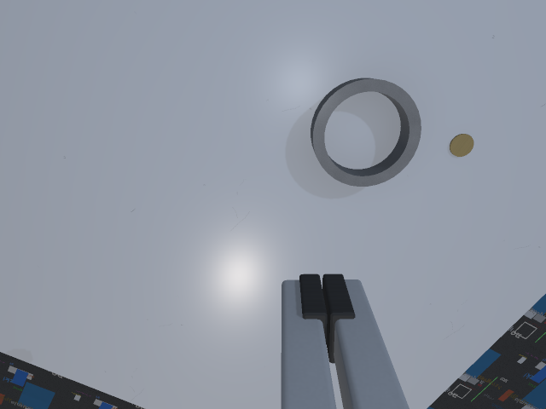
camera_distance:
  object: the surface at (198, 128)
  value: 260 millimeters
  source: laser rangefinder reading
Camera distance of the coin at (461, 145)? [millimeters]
261
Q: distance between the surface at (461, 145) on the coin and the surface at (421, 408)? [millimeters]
274
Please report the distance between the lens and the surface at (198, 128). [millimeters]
260
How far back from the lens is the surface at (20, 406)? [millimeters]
1191
